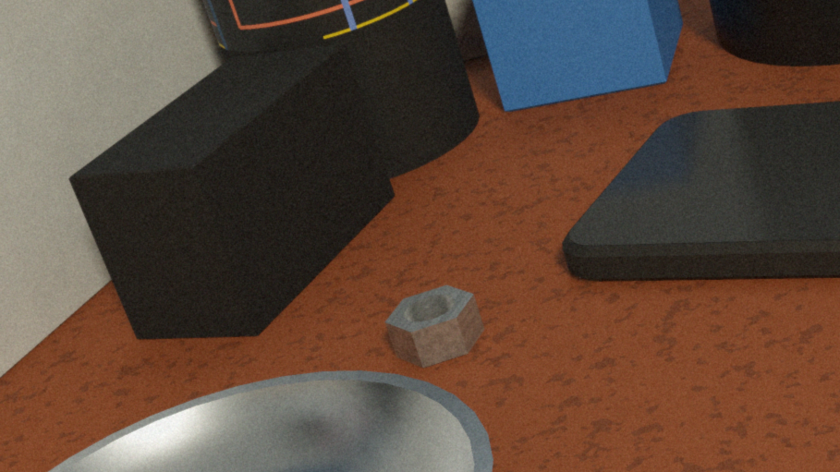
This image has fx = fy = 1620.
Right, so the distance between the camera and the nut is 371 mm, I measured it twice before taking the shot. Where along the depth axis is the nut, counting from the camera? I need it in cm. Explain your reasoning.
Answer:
Distance from the camera ≈ 37.1 cm (given)
So the depth is 37.1 cm.
